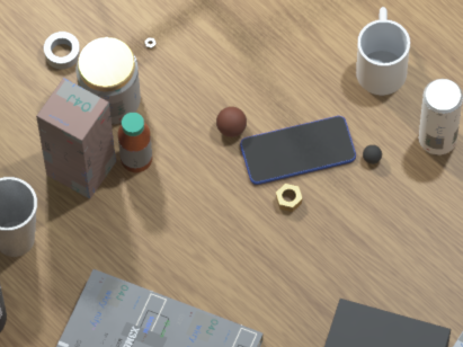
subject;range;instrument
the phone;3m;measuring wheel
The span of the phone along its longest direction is 0.12m.
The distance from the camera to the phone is 3m.
